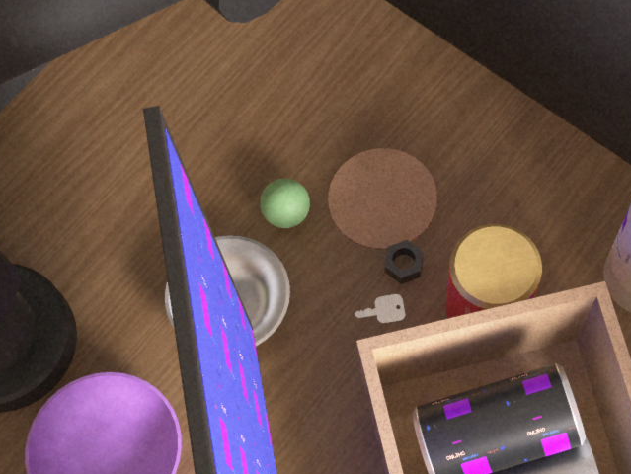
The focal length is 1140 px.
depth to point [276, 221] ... 1024 mm
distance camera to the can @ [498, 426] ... 847 mm
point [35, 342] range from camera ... 992 mm
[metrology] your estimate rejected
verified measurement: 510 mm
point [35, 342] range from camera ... 510 mm
